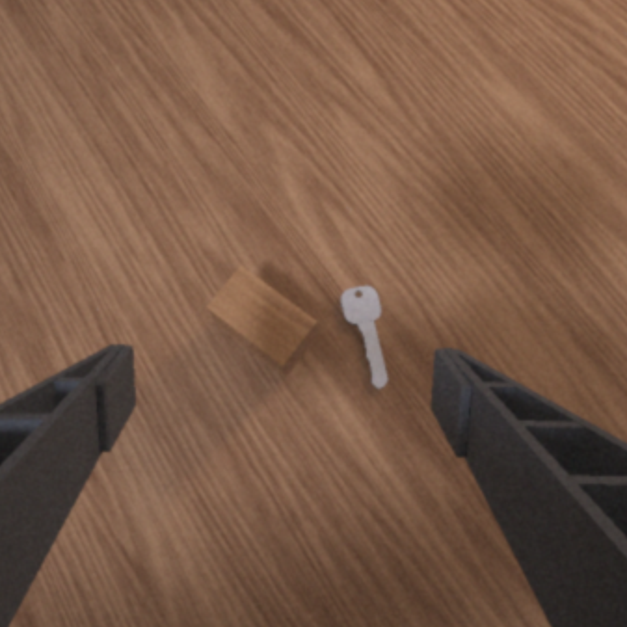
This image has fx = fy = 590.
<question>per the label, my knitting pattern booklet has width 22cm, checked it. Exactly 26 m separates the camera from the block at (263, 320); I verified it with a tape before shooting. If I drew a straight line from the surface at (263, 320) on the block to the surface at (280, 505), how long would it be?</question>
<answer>about 9cm</answer>
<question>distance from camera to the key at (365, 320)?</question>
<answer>about 29cm</answer>
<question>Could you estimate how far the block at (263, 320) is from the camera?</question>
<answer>It looks closer to 26cm, so I'd double-check that 26 m.</answer>
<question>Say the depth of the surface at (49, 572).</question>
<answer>about 27cm</answer>
